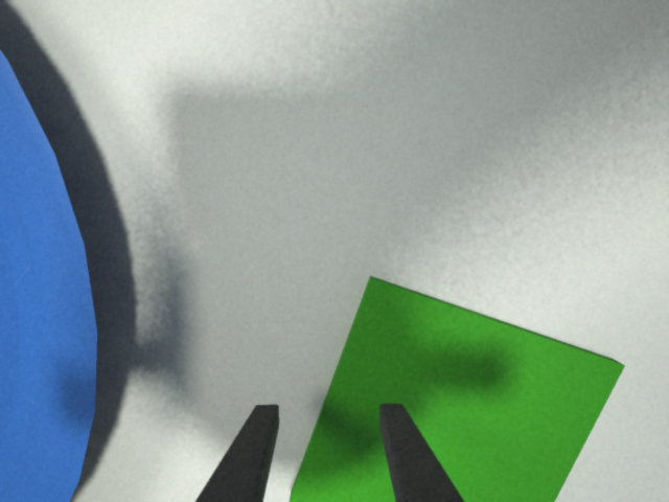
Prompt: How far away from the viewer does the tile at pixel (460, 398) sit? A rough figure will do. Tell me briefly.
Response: Somewhere near 10 centimeters.

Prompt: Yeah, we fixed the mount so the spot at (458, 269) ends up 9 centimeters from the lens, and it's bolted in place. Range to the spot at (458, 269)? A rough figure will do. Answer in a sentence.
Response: I'll go with the given 9 centimeters.

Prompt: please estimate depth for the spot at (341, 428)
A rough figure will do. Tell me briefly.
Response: 9 centimeters.

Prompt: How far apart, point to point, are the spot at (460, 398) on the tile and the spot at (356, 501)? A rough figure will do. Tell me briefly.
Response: 5 centimeters

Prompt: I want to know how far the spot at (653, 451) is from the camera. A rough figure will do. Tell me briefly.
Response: Depth: 10 centimeters.

